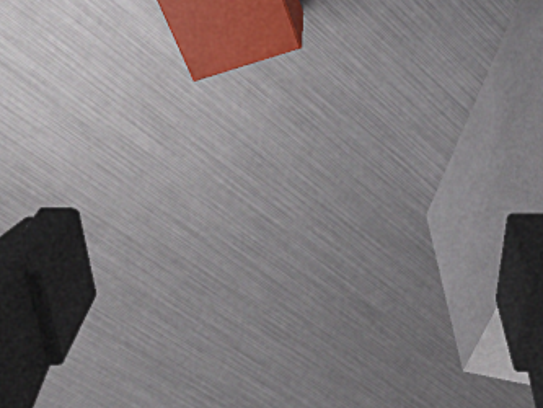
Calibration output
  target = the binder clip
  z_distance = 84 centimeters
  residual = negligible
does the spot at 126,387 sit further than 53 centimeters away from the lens no
